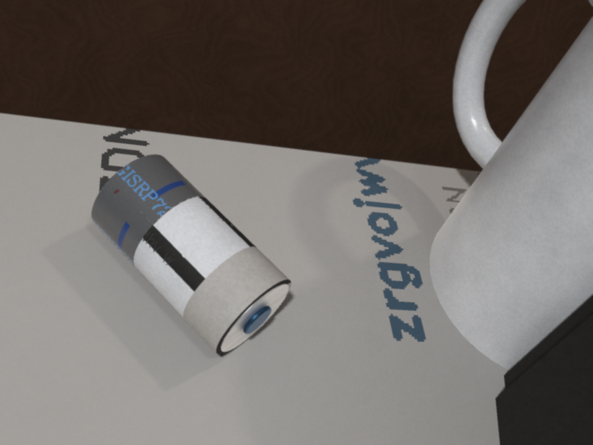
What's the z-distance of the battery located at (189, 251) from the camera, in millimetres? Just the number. 171
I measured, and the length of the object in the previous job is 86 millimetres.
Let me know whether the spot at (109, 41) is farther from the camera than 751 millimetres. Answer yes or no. No
